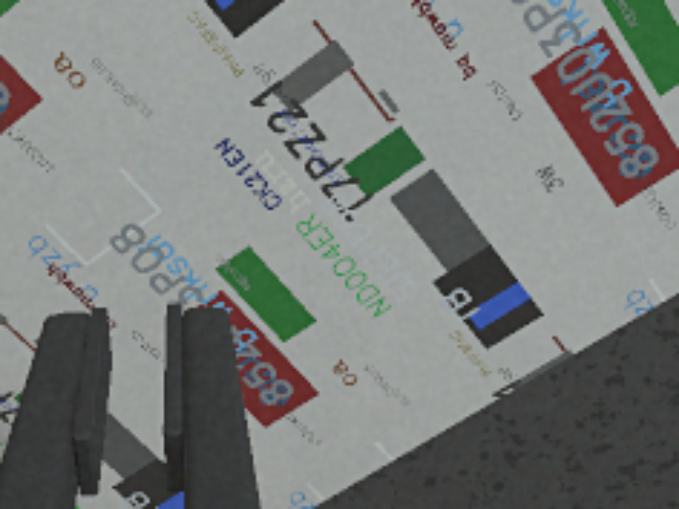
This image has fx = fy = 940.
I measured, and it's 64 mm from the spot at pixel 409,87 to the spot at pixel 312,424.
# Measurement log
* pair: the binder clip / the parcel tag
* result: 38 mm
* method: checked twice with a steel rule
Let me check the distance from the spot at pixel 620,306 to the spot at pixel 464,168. It comes to 39 mm.
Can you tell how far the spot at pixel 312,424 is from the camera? The depth is 169 mm.
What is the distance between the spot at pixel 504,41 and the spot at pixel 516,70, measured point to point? It comes to 5 mm.
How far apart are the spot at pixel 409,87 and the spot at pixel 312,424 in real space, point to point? That's given as 64 mm.
